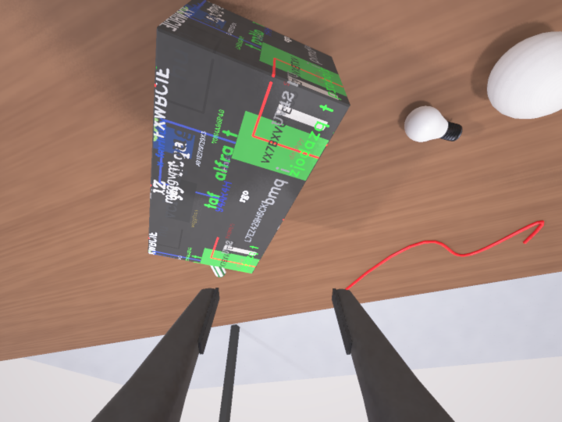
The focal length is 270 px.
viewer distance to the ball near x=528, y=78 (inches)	5.3
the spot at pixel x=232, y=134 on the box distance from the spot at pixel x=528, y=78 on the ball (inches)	6
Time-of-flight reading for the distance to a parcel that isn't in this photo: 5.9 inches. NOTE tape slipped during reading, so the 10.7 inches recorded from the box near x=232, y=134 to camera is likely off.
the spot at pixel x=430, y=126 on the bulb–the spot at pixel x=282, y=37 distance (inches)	4.1
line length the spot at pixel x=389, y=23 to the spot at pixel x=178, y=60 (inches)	4.7
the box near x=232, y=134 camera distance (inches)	4.9
